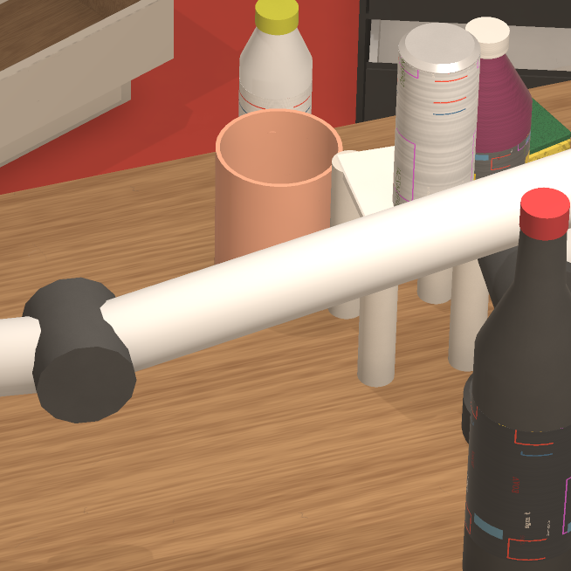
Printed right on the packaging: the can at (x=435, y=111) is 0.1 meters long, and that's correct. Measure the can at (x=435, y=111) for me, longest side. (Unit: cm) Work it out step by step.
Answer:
Actual size ≈ 10.0 cm, as given
Answer: 10.0 cm
